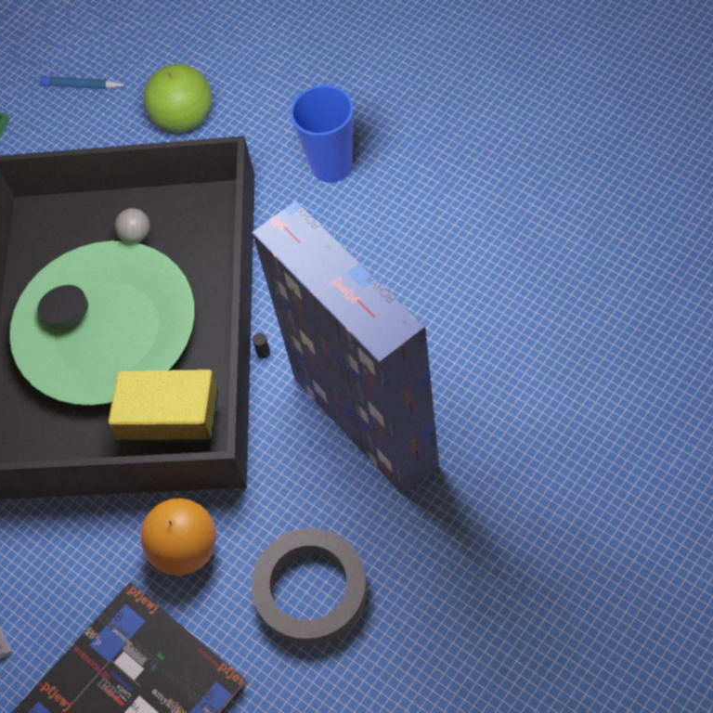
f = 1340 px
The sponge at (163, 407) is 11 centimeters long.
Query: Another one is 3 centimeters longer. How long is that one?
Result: 14 centimeters
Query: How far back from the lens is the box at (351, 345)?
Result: roughly 118.8 centimeters
